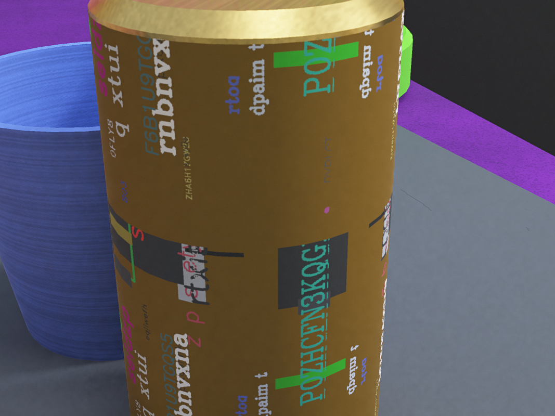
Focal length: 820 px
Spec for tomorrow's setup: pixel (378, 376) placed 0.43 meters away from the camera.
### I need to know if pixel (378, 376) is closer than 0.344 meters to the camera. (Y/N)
Y

